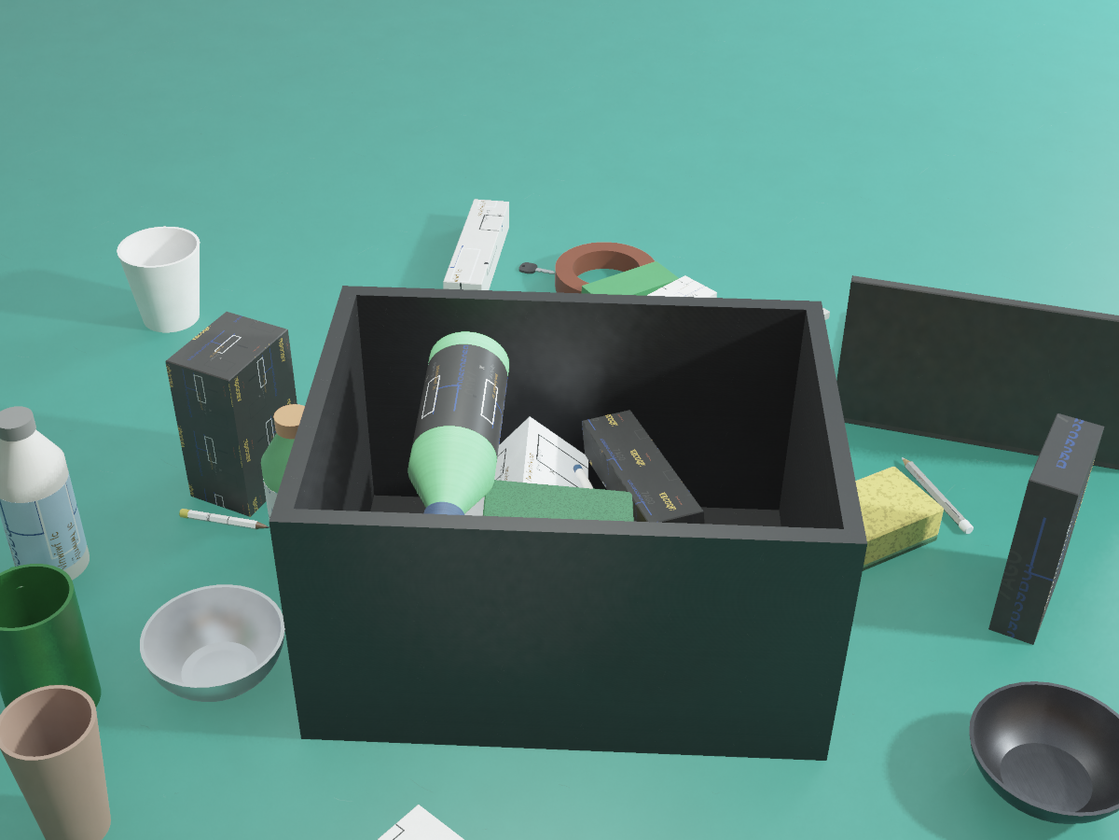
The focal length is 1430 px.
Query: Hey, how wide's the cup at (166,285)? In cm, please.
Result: 7.3 cm
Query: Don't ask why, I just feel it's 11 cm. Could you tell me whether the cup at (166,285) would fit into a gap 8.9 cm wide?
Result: Yep
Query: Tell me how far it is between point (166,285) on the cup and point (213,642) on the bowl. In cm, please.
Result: 47.5 cm
